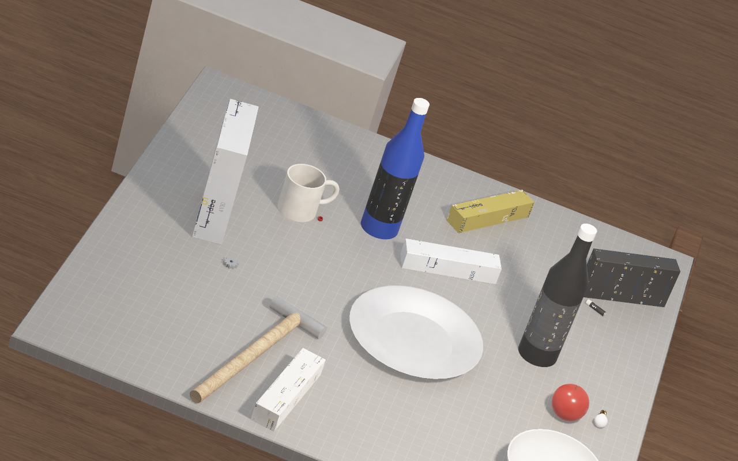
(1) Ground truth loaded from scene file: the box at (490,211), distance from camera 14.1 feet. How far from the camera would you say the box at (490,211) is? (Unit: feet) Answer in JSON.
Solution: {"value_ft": 14.1}
